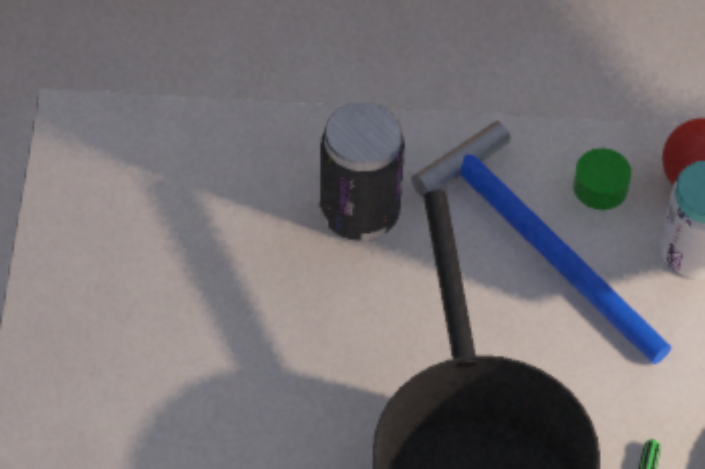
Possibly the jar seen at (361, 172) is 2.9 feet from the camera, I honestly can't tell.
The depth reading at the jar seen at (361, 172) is 7.1 feet.
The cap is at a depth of 7.5 feet.
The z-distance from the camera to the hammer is 7.4 feet.
